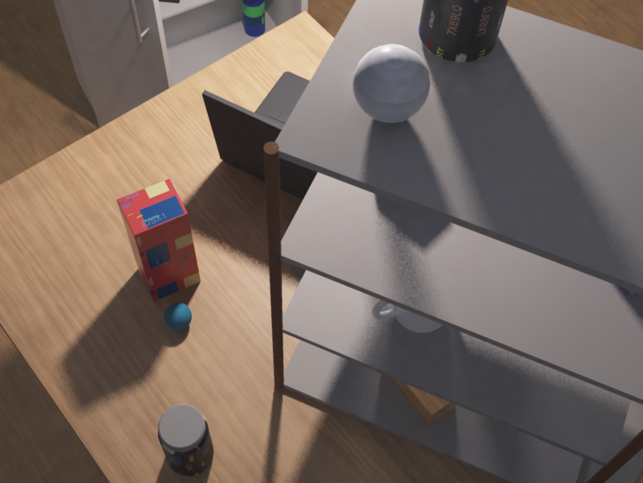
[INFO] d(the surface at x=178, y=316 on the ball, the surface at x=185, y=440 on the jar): 9 in
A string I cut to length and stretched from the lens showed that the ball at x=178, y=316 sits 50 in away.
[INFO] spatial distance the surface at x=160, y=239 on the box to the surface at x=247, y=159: 10 in
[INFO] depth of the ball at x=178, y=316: 50 in
